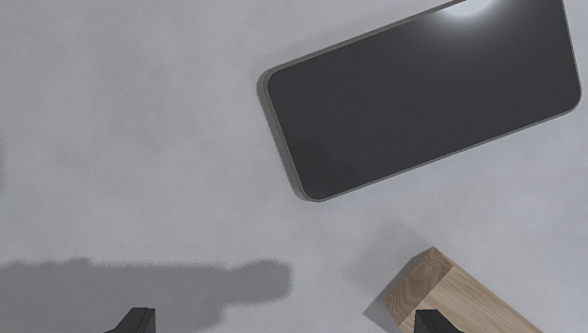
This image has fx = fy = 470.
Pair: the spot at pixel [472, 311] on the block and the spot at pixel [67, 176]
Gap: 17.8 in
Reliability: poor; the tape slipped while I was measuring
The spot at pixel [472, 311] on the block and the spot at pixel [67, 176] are 8.6 in apart.
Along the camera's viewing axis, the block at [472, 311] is 9.6 in out.
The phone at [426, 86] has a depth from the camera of 9.2 in.
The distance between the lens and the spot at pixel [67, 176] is 9.3 in.
